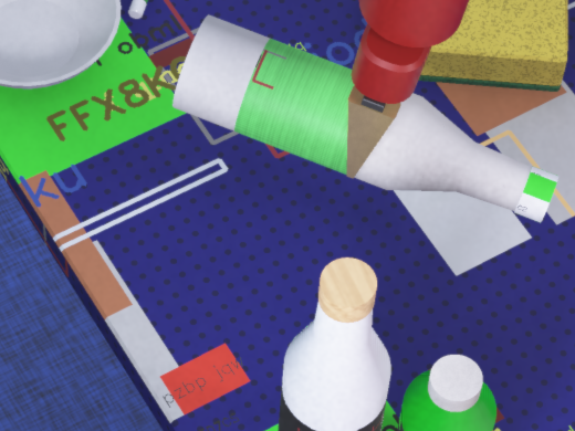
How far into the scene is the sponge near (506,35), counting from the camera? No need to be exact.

roughly 1.5 meters

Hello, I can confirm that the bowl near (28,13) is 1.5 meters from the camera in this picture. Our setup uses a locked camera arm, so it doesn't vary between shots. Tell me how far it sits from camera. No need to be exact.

1.5 meters

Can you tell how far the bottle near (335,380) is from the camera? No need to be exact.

roughly 1.2 meters

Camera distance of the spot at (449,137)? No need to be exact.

roughly 1.3 meters

